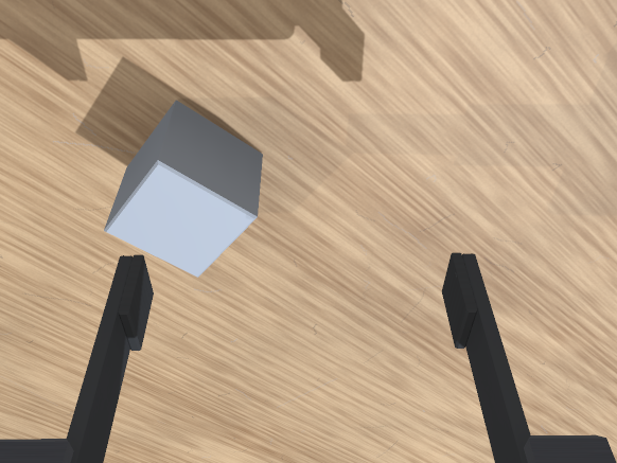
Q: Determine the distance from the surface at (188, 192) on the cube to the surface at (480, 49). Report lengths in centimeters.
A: 9 cm.
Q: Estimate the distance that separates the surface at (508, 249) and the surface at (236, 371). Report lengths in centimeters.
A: 13.1 cm.
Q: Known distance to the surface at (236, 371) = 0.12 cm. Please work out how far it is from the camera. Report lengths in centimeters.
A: About 27 cm, going by the photo. Is 0.12 cm a typo?
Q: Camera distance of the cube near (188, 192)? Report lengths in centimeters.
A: 15.9 cm.
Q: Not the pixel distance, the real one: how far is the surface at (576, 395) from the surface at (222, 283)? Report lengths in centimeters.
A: 18 cm.
